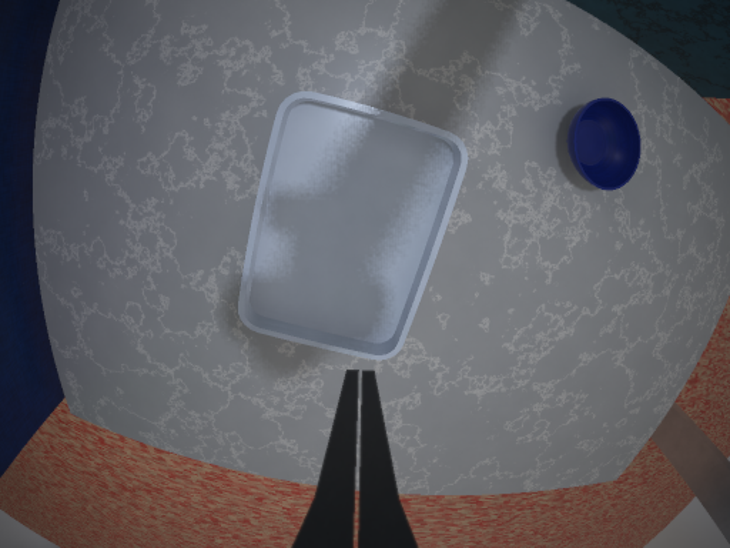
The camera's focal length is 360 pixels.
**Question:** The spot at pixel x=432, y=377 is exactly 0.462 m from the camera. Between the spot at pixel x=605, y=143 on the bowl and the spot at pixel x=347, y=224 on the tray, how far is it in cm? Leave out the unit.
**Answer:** 33.6

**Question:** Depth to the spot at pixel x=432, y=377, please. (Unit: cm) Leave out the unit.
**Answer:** 46.2

